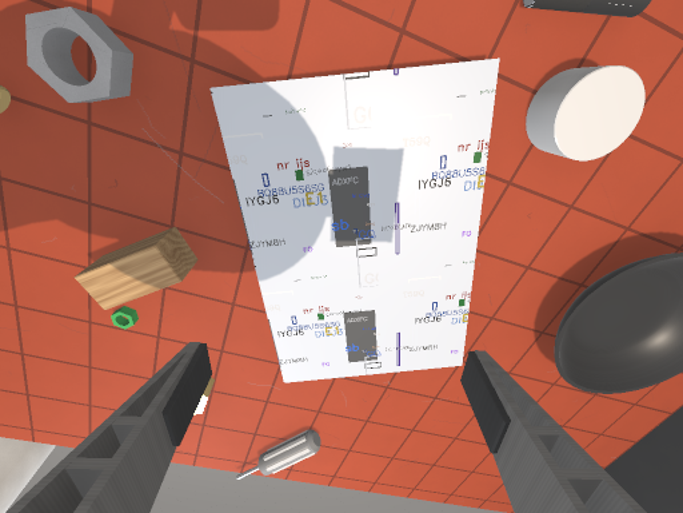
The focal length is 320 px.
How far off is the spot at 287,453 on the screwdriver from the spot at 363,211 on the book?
Roughly 22 centimeters.
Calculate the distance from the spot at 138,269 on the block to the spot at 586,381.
It's about 31 centimeters.
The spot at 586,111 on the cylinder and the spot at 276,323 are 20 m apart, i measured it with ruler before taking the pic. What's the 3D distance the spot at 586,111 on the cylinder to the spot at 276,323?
Roughly 20 centimeters. The 20 m figure must have the wrong number or unit.
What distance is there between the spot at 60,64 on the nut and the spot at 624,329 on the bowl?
37 centimeters
